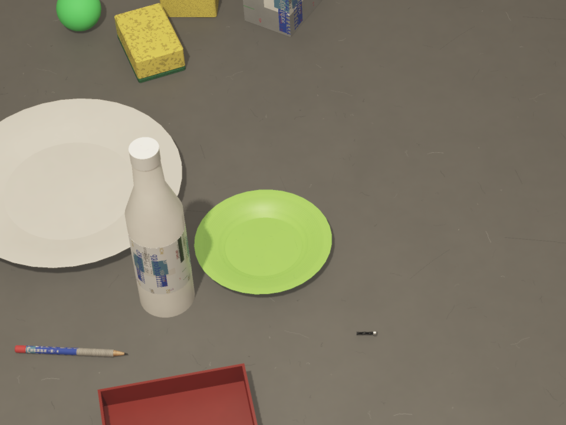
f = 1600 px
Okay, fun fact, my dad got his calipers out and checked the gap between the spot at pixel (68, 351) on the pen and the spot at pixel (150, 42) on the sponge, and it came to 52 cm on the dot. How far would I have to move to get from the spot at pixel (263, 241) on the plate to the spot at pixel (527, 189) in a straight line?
around 36 cm
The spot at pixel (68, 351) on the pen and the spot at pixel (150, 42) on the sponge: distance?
52 cm
